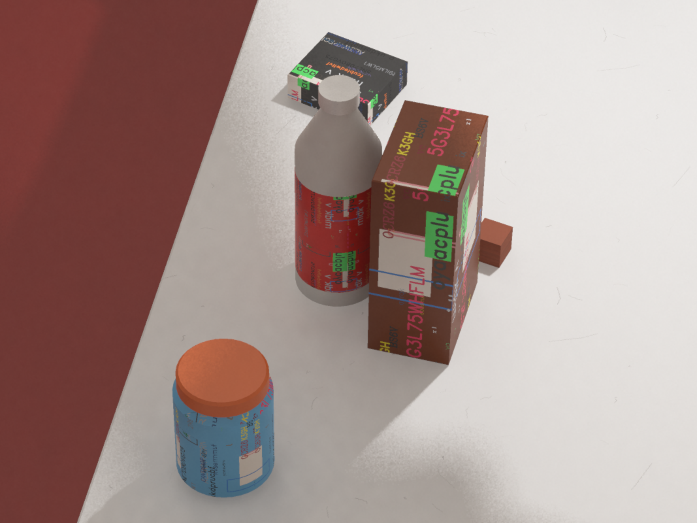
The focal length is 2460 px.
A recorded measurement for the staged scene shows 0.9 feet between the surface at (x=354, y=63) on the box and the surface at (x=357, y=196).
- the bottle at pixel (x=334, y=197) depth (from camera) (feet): 6
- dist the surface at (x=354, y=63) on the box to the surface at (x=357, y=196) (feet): 0.9
